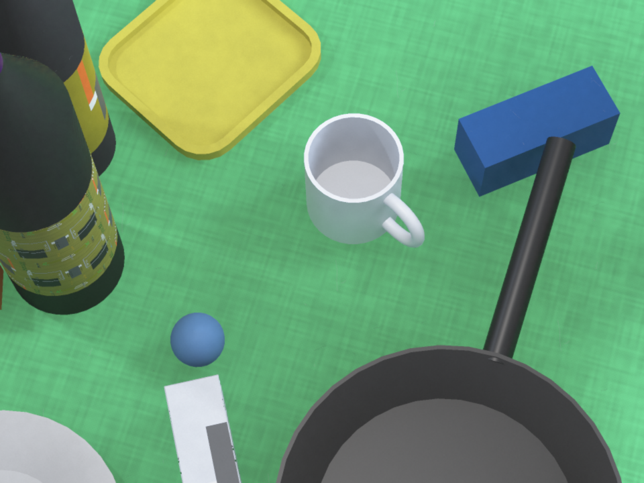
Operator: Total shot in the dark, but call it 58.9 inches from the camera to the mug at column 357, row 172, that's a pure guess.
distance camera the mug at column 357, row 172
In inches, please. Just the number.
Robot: 44.3
